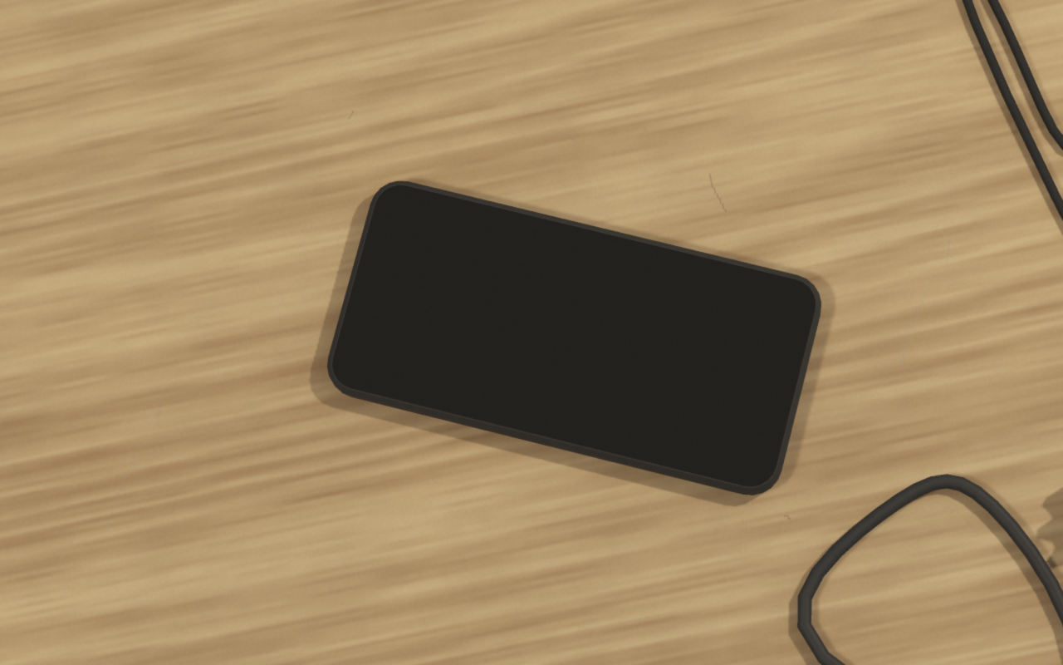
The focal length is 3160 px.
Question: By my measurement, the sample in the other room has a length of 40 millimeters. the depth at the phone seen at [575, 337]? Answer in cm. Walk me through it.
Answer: Physical size: about 15.6 cm
Opposite edges: (349, 280), (801, 392)
Apparent size = sqrt((801 - 349)^2 + (392 - 280)^2) = 466 px
Depth = focal length * physical size / apparent size = 3160 * 15.6 / 466 = 105.8 cm
